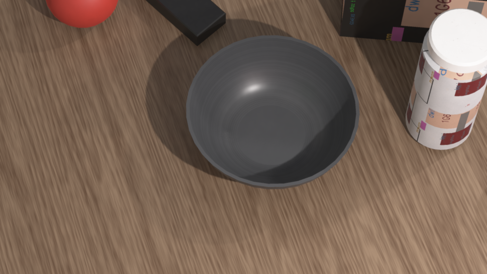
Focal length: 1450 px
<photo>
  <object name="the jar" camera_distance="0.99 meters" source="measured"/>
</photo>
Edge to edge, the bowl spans 0.125 meters.
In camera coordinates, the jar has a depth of 0.99 meters.
